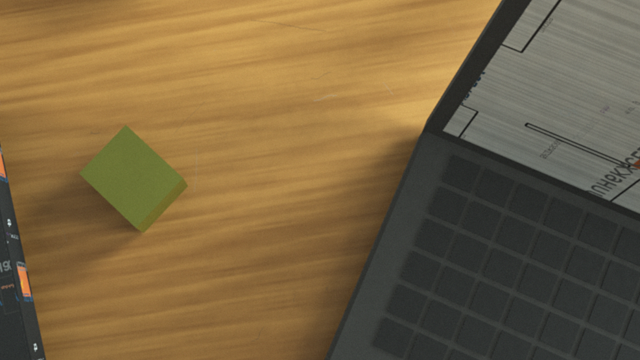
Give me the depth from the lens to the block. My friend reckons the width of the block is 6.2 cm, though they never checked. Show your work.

Actual span ≈ 4.7 cm
Opposite edges: (102, 148), (165, 209)
Span in pixels = √((165 − 102)² + (209 − 148)²) = 88 px
Focal length ≈ 870 px
Depth = focal length × actual span / span in pixels = 870 × 4.7 / 88 = 46.5 cm
